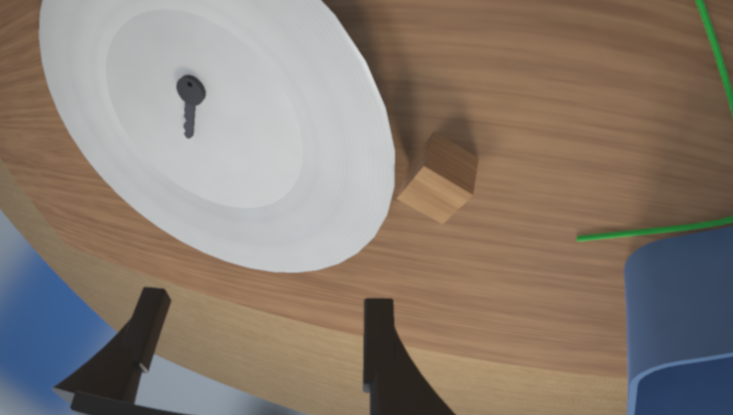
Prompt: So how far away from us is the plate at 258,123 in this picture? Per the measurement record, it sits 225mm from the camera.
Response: 225mm from the camera.

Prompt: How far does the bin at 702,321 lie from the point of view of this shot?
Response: 153mm.

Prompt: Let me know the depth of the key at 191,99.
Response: 221mm.

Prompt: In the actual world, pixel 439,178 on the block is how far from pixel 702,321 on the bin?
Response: Straight line: 157mm.

